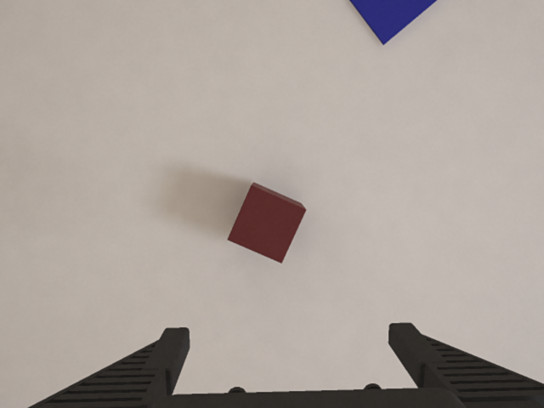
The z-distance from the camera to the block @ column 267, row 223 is 21.1 cm.
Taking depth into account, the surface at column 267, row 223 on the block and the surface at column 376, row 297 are 10.7 cm apart.
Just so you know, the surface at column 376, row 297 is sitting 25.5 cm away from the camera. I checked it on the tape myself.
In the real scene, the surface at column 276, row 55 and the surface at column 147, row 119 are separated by 9.8 cm, point to point.
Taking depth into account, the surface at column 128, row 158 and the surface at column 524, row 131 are 27.5 cm apart.
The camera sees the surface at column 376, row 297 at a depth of 25.5 cm.
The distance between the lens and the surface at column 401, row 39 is 23.5 cm.
